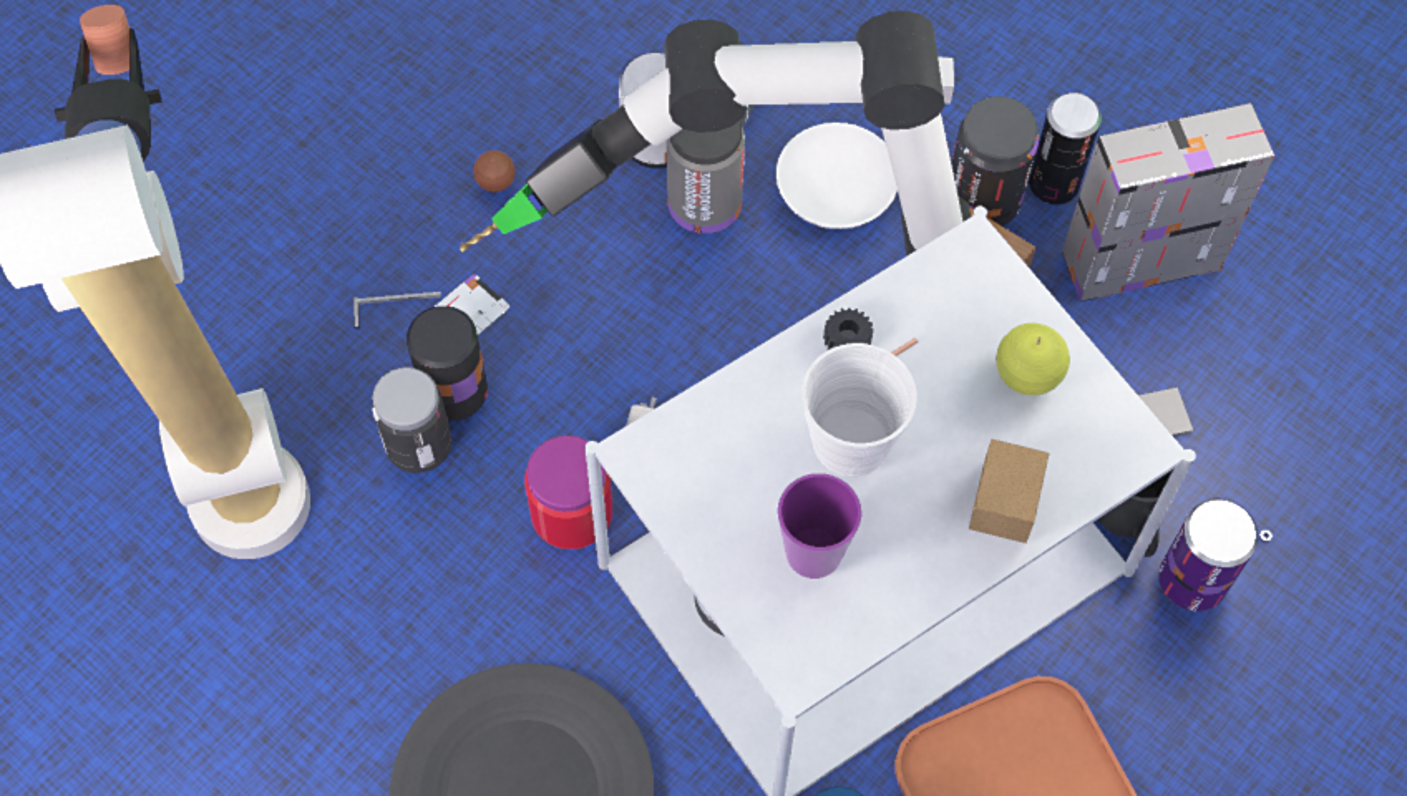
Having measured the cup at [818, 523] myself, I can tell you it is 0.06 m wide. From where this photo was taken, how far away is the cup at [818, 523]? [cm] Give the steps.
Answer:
Actual size = 6.0 cm, as given
Opposite edges: (780, 525), (858, 525)
Size in pixels = 858 − 780 = 78 px
Focal length ≈ 2070 px
Depth = focal length × actual size / size in pixels = 2070 × 6.0 / 78 = 159.2 cm
